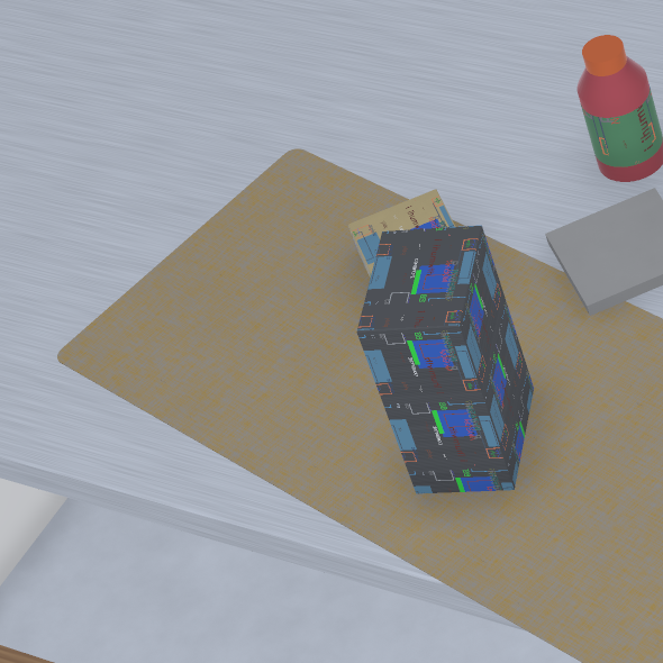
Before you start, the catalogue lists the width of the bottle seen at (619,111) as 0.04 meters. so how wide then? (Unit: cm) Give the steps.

Actual size ≈ 4.0 cm (given)
So the width is 4.0 cm.
